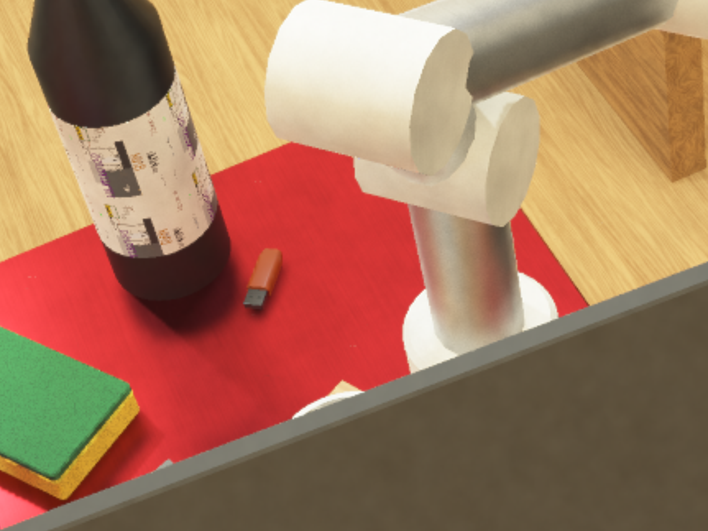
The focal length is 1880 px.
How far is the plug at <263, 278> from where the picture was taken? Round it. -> 115 centimeters
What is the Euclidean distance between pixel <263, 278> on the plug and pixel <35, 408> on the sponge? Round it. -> 16 centimeters
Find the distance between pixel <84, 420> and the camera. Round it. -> 108 centimeters
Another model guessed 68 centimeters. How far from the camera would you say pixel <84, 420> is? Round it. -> 108 centimeters
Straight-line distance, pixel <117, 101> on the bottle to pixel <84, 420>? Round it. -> 18 centimeters
